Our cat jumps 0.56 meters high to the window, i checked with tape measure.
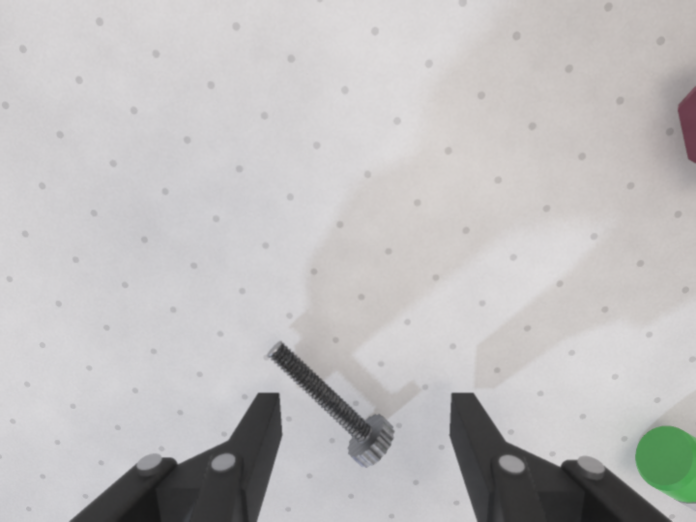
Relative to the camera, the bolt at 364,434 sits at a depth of 0.11 meters.
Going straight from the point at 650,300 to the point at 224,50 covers 0.13 meters.
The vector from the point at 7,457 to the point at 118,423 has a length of 0.04 meters.
